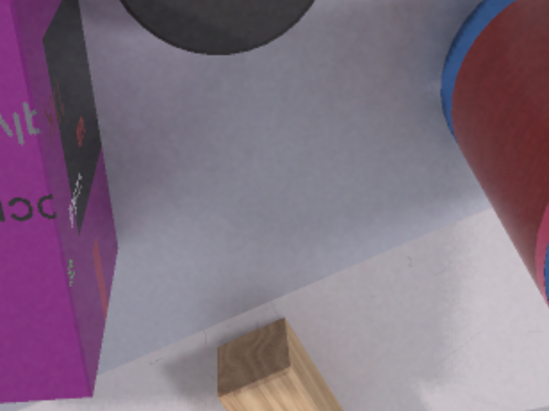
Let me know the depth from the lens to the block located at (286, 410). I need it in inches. 11.7 in.
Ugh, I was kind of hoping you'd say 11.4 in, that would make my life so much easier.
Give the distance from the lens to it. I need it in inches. 11.7 in.
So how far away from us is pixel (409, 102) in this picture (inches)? 11 in.
